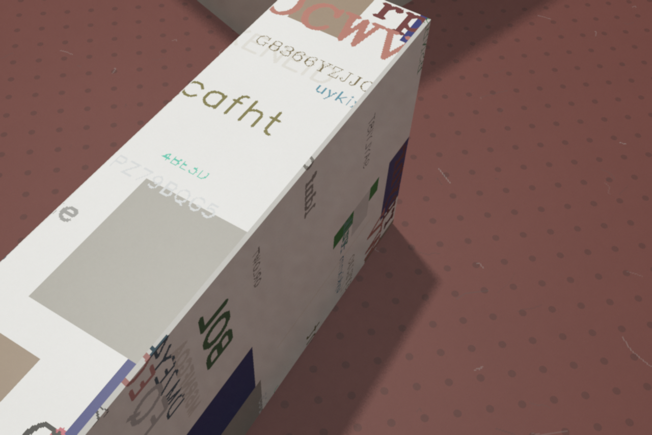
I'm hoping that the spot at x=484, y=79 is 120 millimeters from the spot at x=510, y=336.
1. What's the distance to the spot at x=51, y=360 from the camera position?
135 millimeters
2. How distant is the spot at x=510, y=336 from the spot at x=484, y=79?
121 millimeters
